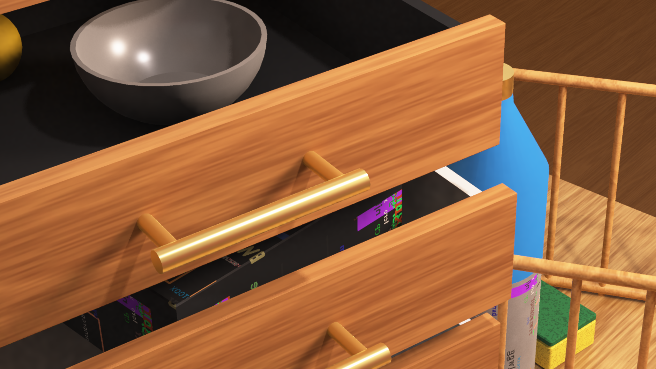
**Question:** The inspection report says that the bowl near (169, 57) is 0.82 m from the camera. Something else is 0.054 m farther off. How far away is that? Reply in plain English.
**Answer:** Going by the figure you gave, it's 0.874 m.

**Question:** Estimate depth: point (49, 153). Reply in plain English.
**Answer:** The depth is 0.752 m.

